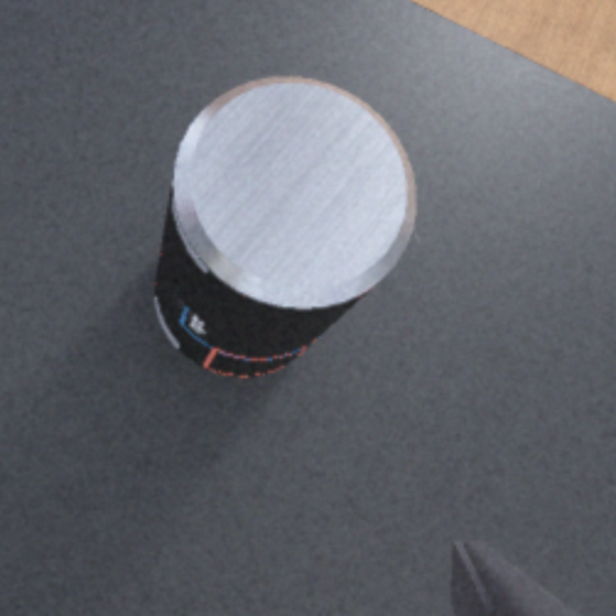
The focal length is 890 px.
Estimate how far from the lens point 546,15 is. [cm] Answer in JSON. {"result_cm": 126}
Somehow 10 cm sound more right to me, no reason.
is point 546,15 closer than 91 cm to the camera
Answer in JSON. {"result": false}
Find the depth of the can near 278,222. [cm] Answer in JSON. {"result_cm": 22.8}
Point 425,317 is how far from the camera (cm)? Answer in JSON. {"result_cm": 36.2}
